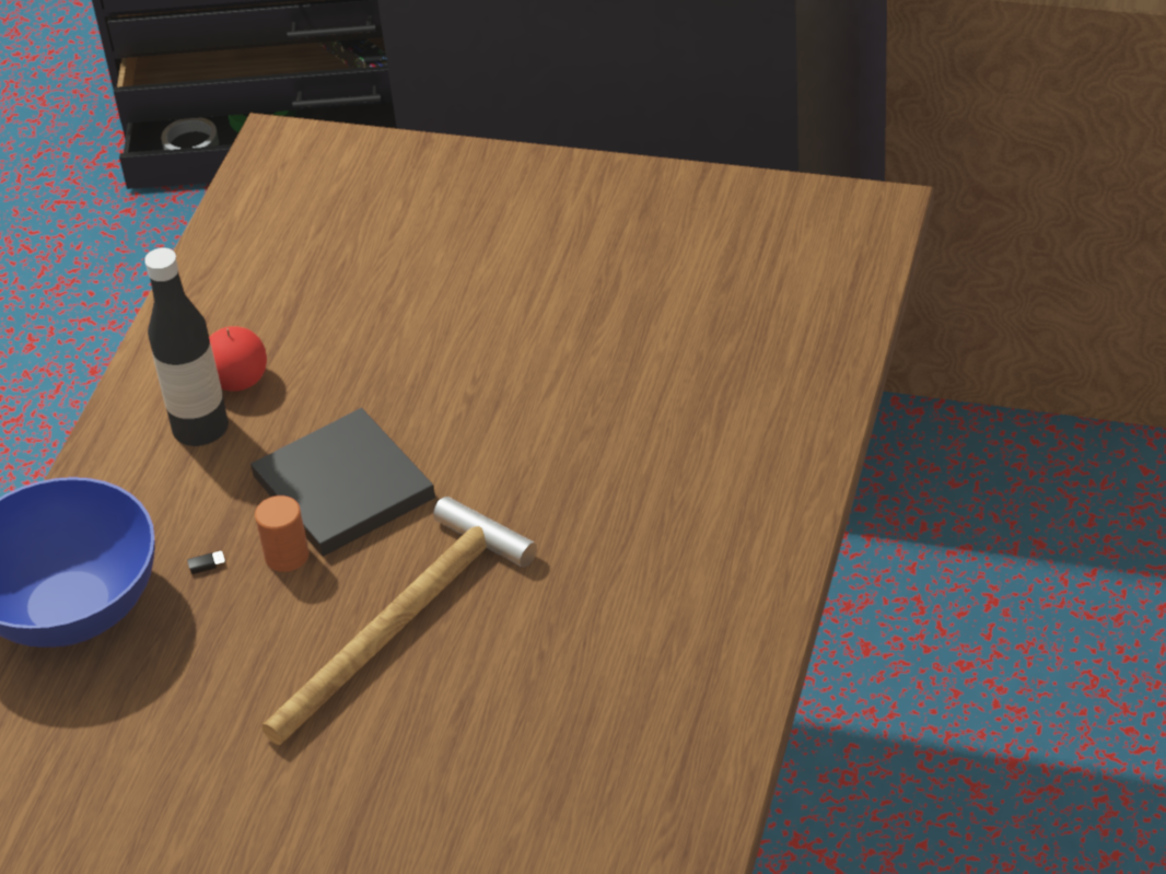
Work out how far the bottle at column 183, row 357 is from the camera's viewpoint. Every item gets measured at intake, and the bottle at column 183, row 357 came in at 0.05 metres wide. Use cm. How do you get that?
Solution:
Actual span ≈ 5.0 cm (given)
Endpoints: (152, 354), (209, 340)
Span in pixels = √((209 - 152)² + (354 - 340)²) = 59 px
Focal length ≈ 2650 px
Distance = focal length × actual span / span in pixels = 2650 × 5.0 / 59 = 224.6 cm
